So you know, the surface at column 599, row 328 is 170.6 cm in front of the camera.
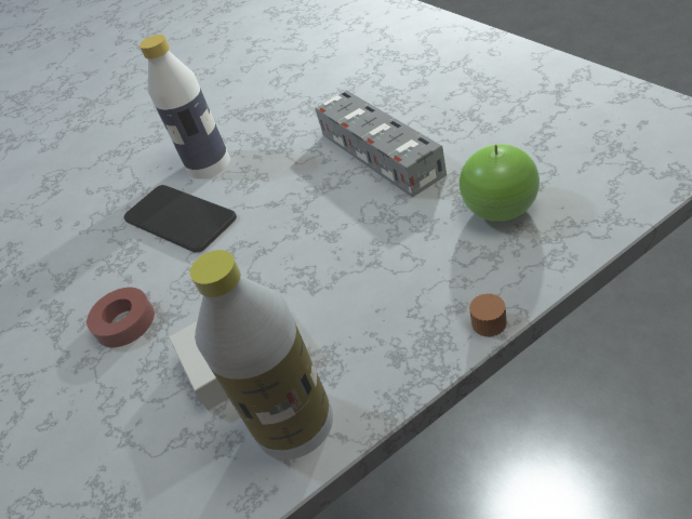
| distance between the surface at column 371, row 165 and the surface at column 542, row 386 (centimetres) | 103.6 |
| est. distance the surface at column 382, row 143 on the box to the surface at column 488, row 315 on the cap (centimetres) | 26.7 |
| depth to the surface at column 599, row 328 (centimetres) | 170.6 |
